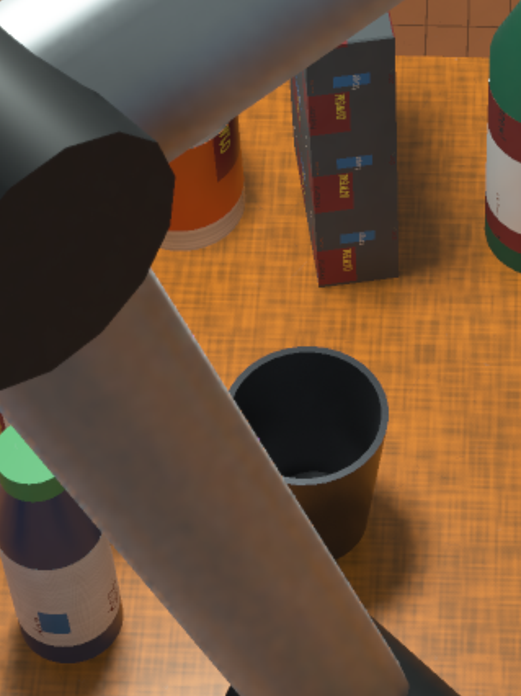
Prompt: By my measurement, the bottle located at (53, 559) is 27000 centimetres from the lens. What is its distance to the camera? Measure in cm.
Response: About 101.3 centimetres, going by the photo. Is 27000 centimetres a typo?

